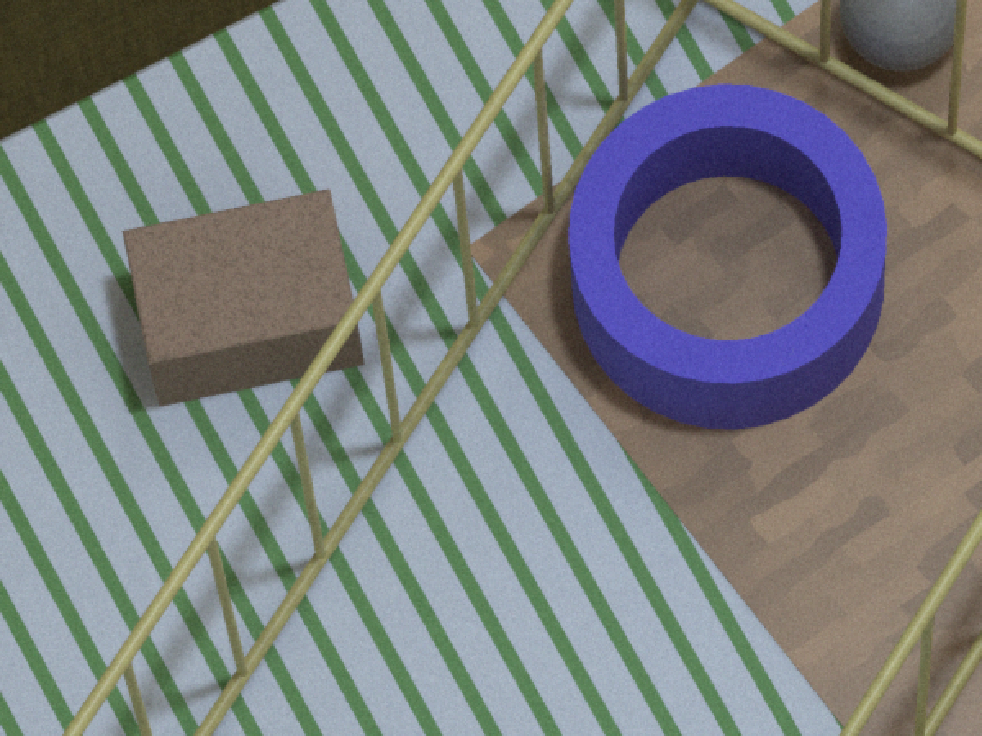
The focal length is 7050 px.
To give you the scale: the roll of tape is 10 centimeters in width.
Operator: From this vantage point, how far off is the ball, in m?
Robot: 2.28 meters
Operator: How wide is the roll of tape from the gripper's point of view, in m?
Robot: 0.1 meters
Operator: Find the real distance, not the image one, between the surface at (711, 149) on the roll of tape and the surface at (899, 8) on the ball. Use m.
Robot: 0.08 meters
